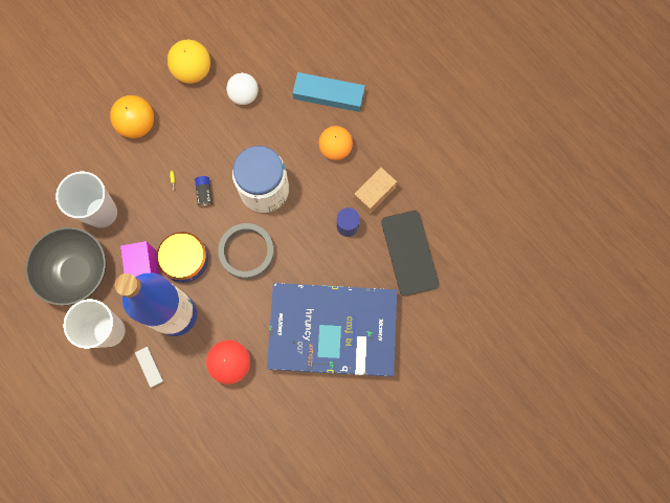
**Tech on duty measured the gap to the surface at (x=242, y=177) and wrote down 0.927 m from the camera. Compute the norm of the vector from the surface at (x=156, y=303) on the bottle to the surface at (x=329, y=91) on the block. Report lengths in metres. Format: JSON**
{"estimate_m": 0.41}

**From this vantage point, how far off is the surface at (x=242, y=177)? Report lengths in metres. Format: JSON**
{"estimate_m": 0.927}

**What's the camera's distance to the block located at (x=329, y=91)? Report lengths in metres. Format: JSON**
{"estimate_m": 1.028}

